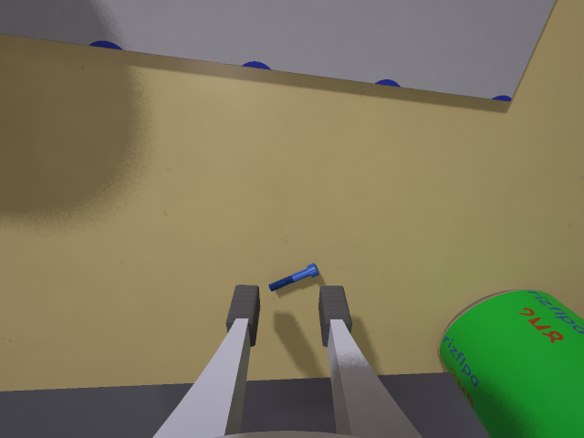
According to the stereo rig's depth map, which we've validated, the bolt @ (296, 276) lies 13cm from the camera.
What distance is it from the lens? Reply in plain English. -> I'll go with the given 13cm.
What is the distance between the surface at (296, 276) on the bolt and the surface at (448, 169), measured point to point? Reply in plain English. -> It comes to 8.5cm.
